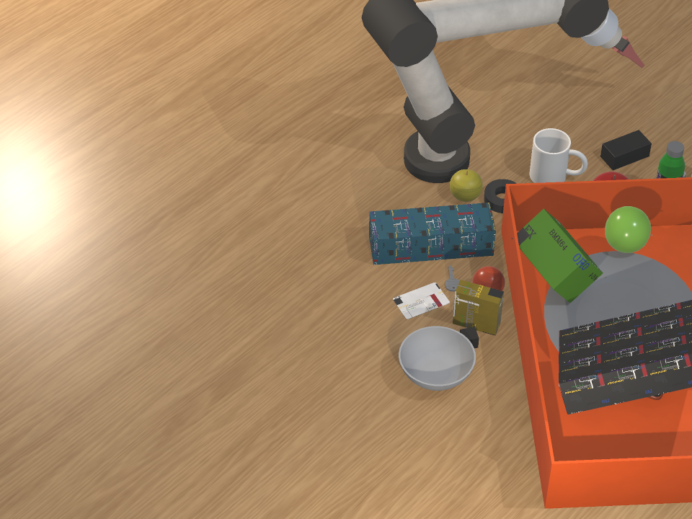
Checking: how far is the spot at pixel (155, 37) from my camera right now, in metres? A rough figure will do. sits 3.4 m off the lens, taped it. 3.4
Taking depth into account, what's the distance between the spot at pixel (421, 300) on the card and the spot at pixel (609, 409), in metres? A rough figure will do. 0.4
